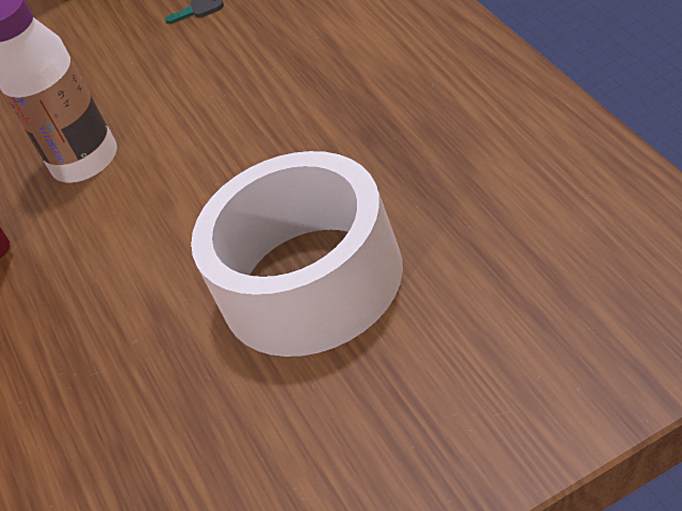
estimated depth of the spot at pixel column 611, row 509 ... 154.5 centimeters
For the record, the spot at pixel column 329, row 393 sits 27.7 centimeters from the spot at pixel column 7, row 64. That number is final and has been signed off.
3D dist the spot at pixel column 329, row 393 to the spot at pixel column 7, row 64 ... 27.7 centimeters
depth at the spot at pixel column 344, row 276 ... 62.8 centimeters
